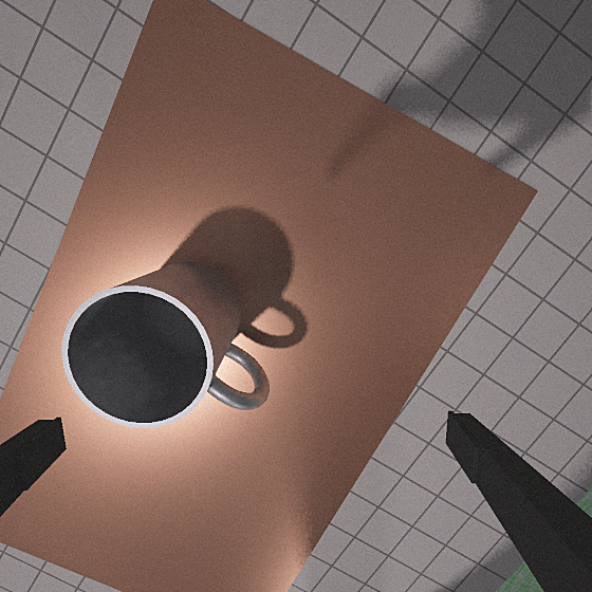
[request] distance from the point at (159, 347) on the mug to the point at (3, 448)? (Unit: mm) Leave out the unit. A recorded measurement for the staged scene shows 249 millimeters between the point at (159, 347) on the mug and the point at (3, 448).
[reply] 249
